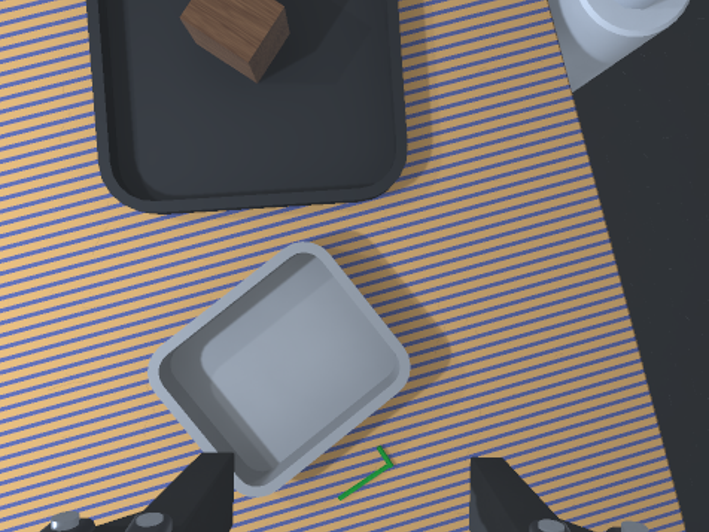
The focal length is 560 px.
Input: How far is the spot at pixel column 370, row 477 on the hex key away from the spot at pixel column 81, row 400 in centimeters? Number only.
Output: 21.7
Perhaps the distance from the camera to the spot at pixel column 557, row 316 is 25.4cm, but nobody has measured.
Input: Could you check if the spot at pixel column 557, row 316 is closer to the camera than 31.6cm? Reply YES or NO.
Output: NO
